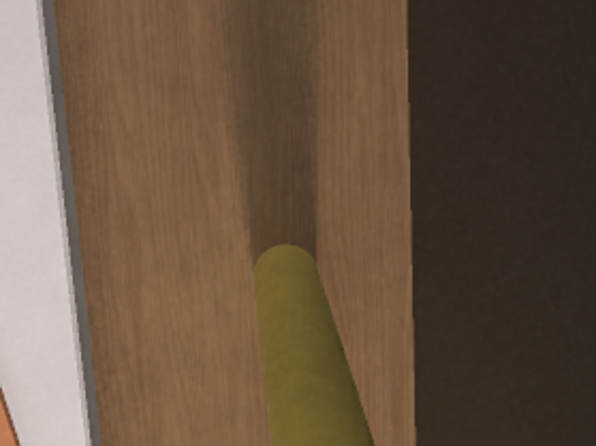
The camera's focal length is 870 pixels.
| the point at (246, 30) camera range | 1.123 metres |
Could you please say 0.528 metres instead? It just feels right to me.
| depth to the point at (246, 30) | 1.123 metres |
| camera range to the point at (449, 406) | 1.072 metres |
